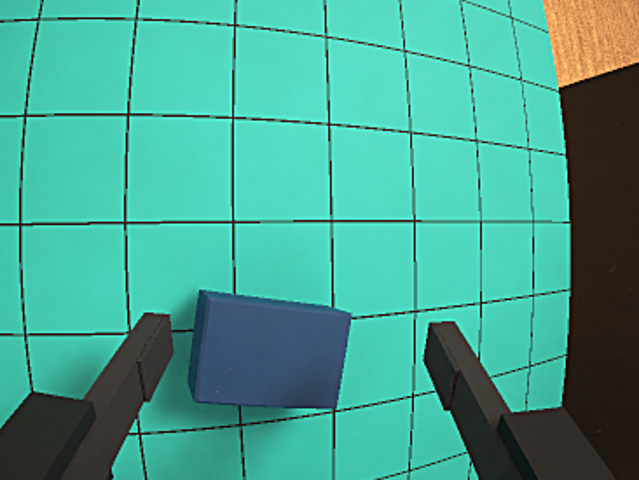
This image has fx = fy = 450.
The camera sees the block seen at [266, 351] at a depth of 179 mm.
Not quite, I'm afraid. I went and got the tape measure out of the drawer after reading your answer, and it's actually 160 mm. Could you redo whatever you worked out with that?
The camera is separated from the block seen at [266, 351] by 160 mm.
